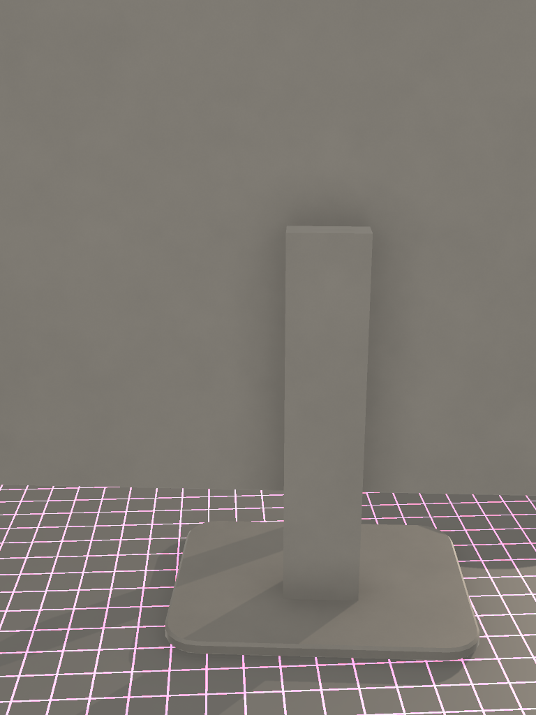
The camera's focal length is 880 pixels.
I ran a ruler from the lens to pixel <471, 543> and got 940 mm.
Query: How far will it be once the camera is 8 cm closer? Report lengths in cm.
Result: 86 cm
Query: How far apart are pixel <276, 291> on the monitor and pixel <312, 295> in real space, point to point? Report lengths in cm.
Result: Approximately 4.6 cm
